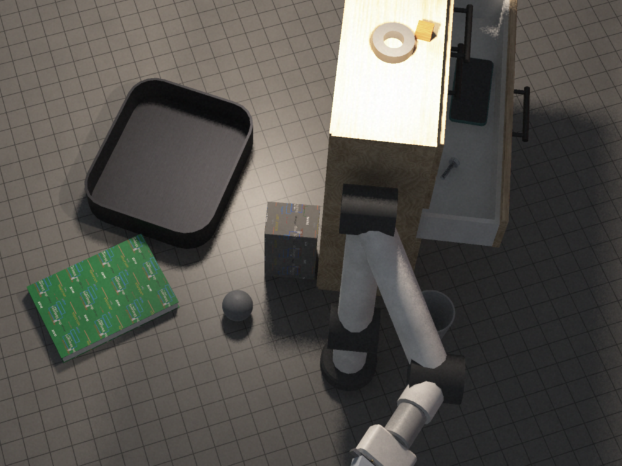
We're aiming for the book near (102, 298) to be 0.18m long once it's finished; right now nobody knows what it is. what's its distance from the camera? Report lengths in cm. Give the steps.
Physical size: about 23.4 cm
Edges: (45, 324), (160, 269)
Size in pixels = sqrt((160 - 45)^2 + (324 - 269)^2) = 127 px
Focal length: about 1280 px
Distance = focal length * physical size / size in pixels = 1280 * 23.4 / 127 = 235.8 cm
